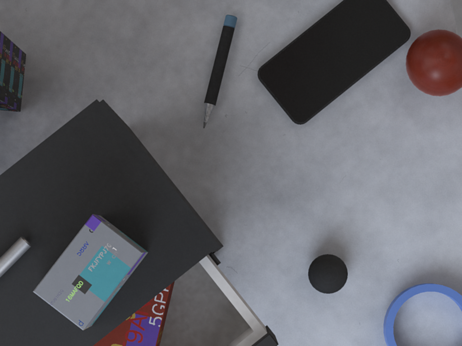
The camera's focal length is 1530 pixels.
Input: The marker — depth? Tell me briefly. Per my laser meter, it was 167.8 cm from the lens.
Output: Based on your figure, 167.8 cm.
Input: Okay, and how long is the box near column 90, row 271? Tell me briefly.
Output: It's 8.6 cm long.
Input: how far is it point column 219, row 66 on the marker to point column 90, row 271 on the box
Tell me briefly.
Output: It comes to 45.3 cm.
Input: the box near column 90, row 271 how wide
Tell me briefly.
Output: 5.9 cm wide.
